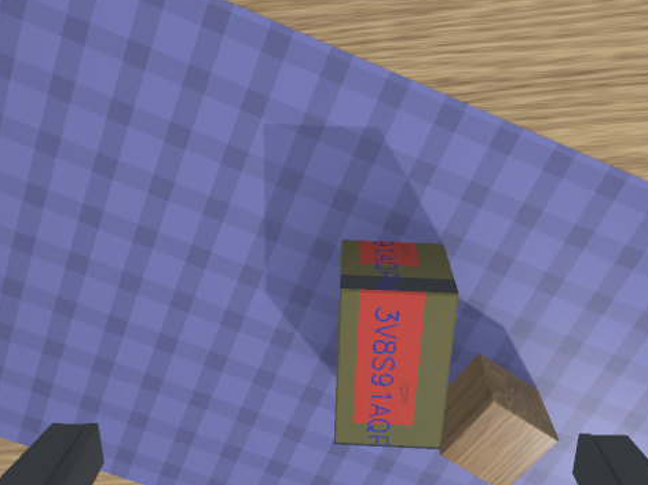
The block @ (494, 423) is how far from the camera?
27 cm.
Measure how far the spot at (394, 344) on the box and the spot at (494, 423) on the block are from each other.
6.3 cm.
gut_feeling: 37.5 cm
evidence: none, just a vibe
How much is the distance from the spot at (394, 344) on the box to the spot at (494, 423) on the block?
6.3 cm.
